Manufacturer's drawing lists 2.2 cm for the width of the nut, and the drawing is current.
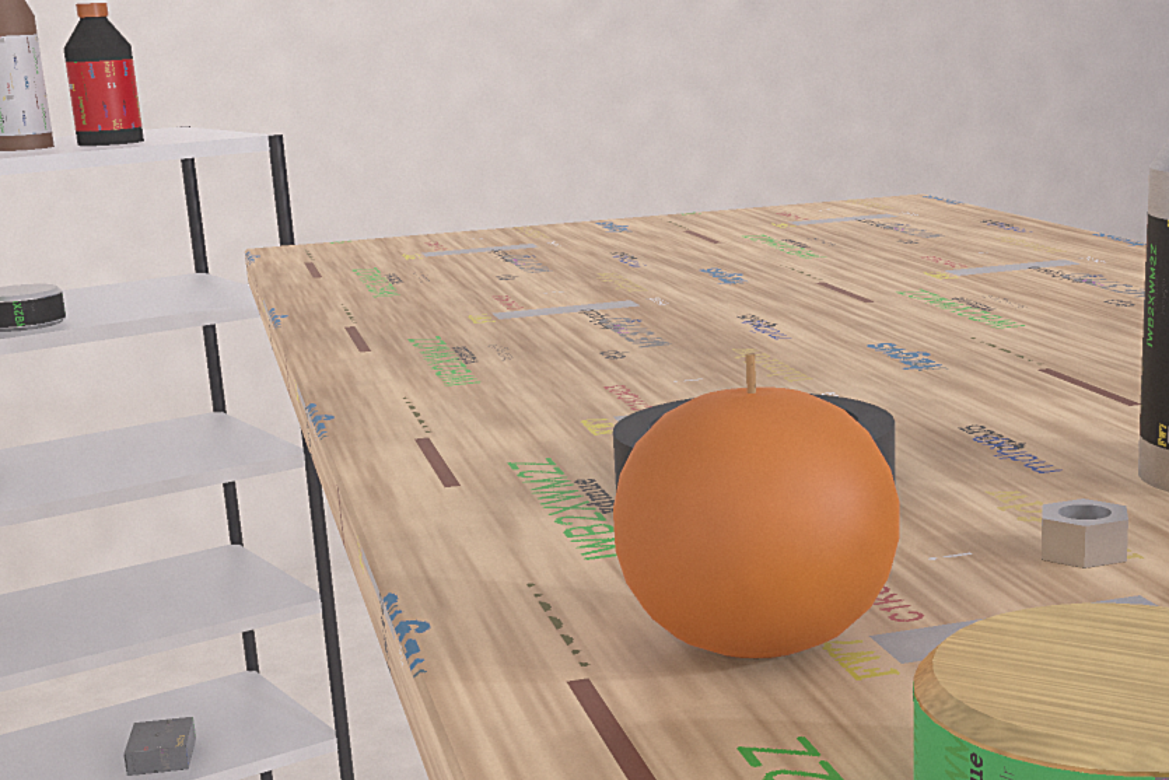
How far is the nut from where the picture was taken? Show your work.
True size ~ 2.2 cm (from the question)
Edge pixels: (1042, 533), (1127, 533)
Apparent size = 1127 - 1042 = 85 px
Focal length ~ 1710 px
Depth = focal length * true size / apparent size = 1710 * 2.2 / 85 = 44.3 cm
